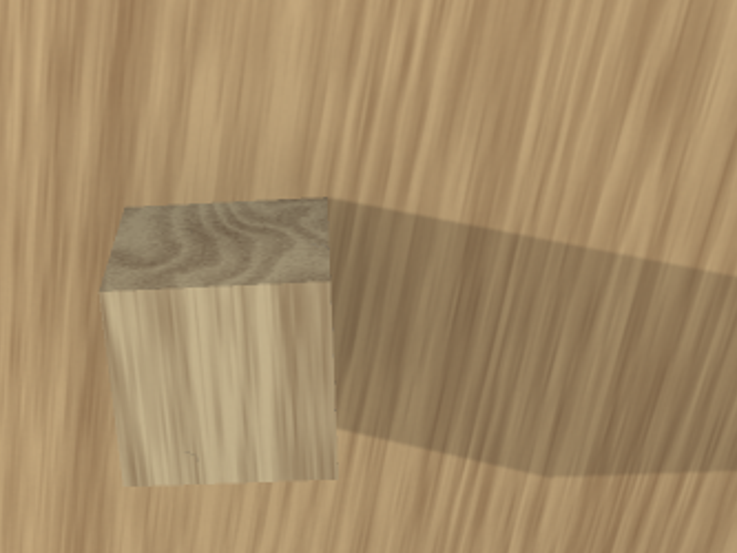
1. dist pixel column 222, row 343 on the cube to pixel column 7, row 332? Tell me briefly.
Around 4cm, point to point.
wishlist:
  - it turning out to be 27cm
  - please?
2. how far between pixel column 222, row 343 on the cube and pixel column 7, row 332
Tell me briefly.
About 4cm apart.
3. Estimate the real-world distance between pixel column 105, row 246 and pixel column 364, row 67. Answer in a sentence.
The distance is about 4cm.
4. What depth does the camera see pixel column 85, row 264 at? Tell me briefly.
Estimated at 19cm.
